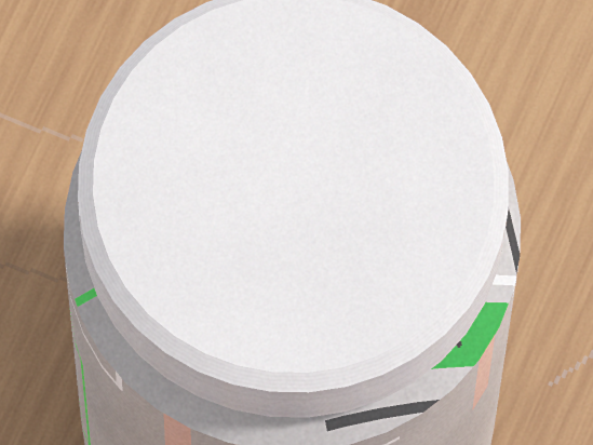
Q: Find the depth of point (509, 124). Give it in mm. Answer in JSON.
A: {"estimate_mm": 798}
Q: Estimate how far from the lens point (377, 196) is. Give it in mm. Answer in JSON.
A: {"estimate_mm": 684}
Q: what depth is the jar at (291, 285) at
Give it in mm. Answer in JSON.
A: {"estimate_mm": 680}
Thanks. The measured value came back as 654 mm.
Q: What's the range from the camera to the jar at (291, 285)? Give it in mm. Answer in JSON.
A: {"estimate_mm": 654}
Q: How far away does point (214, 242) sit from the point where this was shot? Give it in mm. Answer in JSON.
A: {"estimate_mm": 656}
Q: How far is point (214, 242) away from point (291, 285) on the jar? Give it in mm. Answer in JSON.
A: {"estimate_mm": 11}
